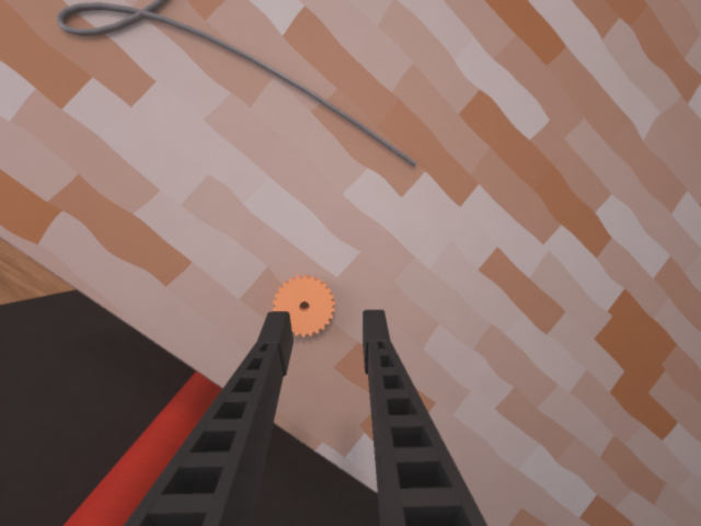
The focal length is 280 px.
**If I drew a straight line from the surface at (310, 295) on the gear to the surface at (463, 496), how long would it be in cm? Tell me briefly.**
The distance is about 18.8 cm.

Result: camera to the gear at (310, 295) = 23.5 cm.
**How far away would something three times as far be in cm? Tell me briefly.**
Going by the figure you gave, it's 70.5 cm.

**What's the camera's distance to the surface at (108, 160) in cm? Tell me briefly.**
21.3 cm from the camera.

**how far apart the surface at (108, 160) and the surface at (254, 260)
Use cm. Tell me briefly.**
13.2 cm

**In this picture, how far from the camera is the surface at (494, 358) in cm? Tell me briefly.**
Depth: 27.8 cm.

